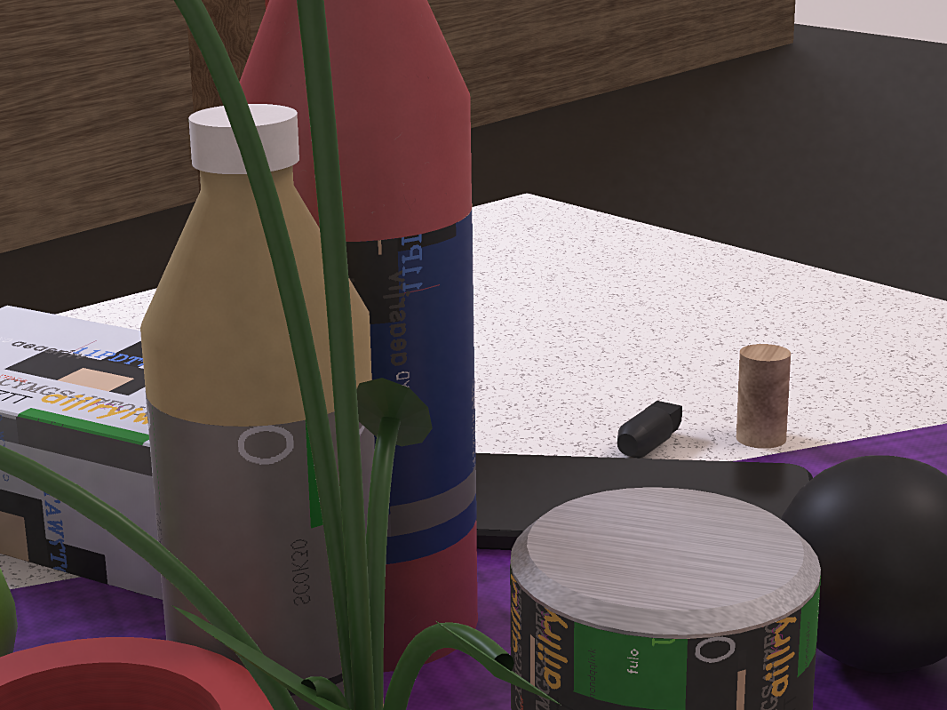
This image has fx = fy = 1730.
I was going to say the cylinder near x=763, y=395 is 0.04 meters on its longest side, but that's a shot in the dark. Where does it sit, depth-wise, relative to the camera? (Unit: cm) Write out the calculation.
Actual size ~ 4.5 cm
Edge pixels: (761, 448), (765, 344)
Apparent size = sqrt((765 - 761)**2 + (448 - 344)**2) = 104 px
Distance = focal length * actual size / apparent size = 1730 * 4.5 / 104 = 74.9 cm
